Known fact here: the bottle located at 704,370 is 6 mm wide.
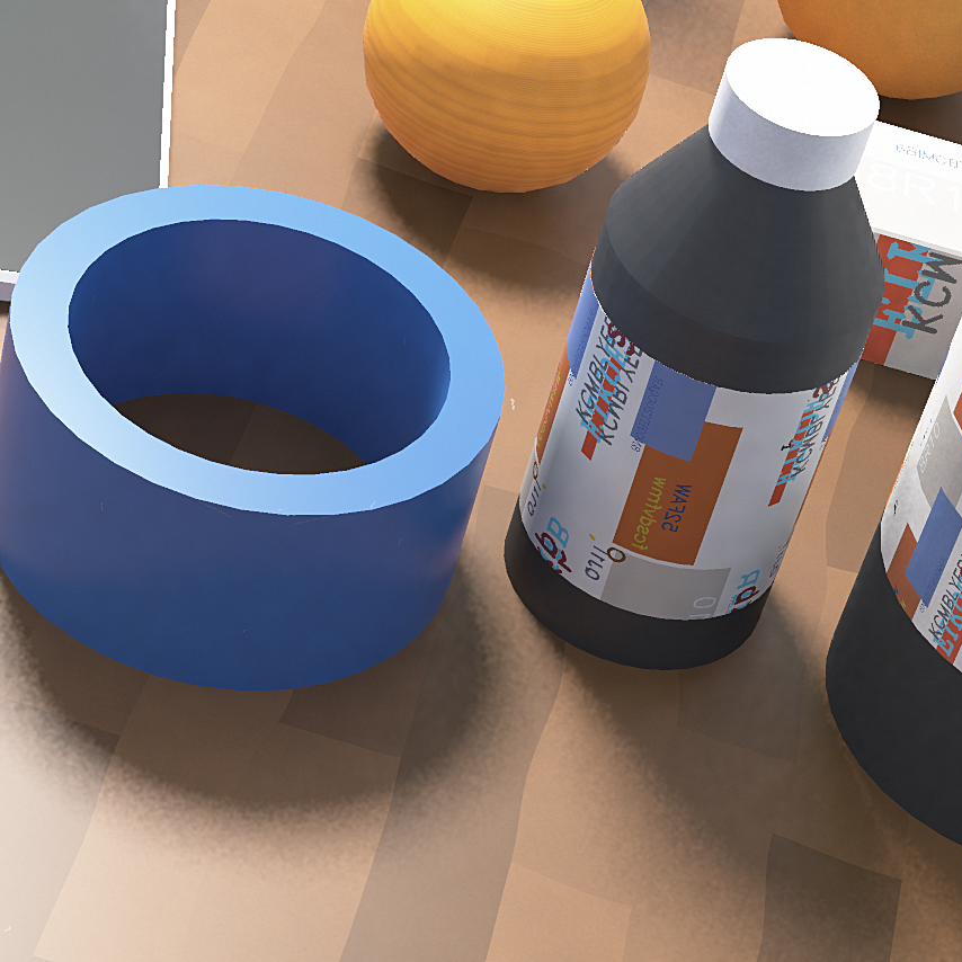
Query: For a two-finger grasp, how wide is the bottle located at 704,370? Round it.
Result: It looks closer to 6 cm, so I'd double-check that 6 mm.
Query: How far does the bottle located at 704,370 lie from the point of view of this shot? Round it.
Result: approximately 65 cm
